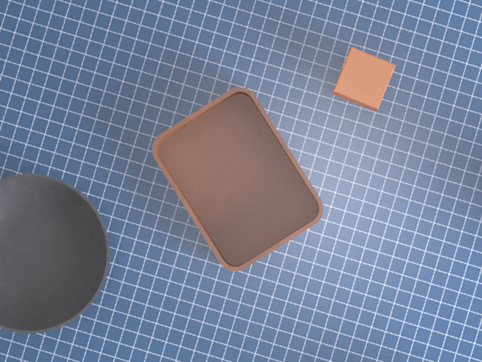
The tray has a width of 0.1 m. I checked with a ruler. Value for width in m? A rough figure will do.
0.1 m
